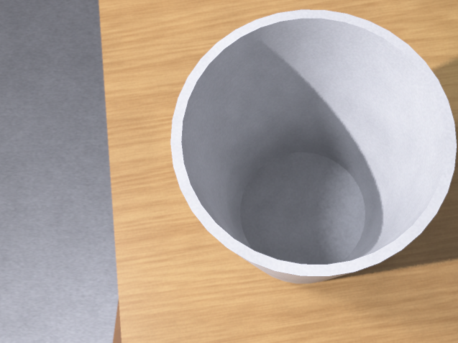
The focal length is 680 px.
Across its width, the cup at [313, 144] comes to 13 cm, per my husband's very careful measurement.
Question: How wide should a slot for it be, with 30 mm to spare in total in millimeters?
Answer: 160 mm

